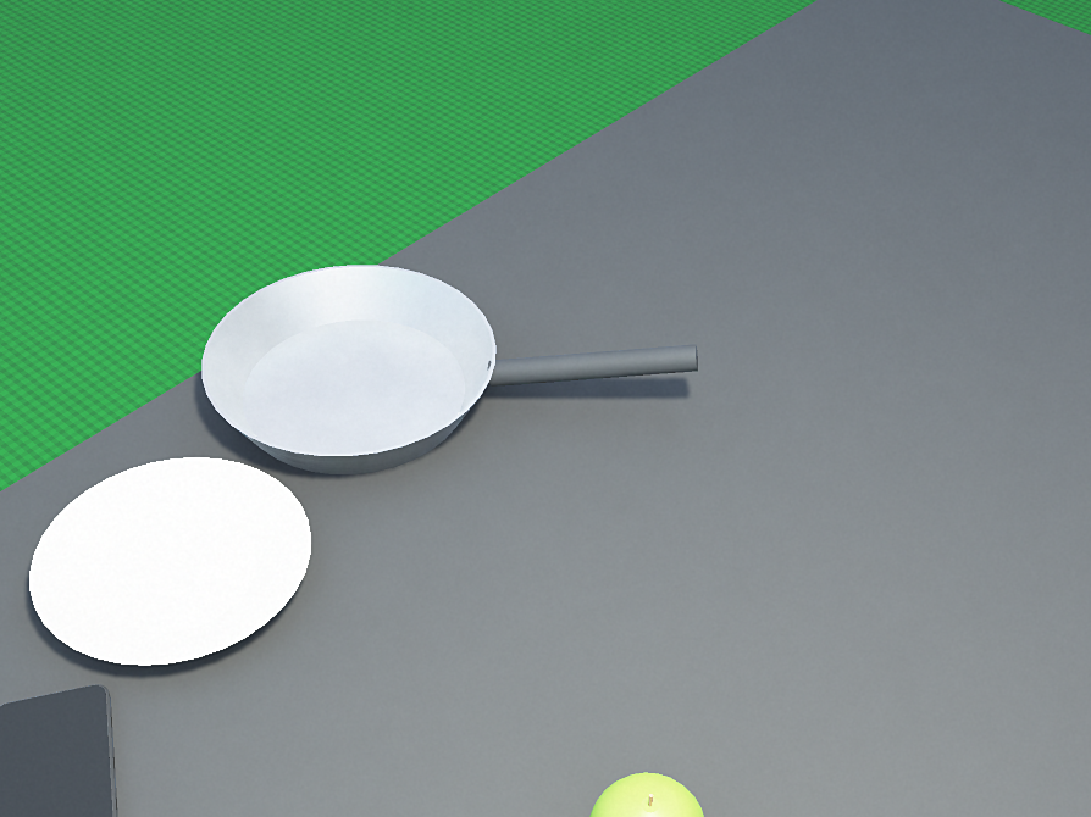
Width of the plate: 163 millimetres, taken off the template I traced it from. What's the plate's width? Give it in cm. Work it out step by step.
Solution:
True size = 16.3 cm, as given
So the width is 16.3 cm.
